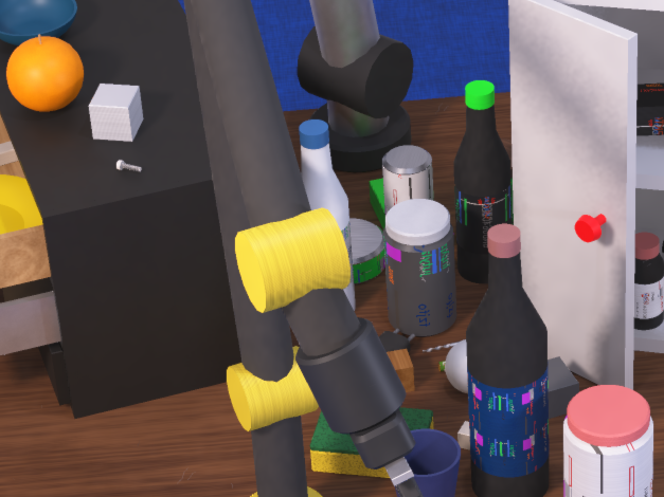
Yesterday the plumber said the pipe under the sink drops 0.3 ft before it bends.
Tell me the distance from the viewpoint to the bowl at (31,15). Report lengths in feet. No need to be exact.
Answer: Roughly 9 ft
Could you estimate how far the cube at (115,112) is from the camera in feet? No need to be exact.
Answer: Roughly 9 ft
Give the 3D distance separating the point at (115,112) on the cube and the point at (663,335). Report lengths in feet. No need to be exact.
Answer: Roughly 2 ft
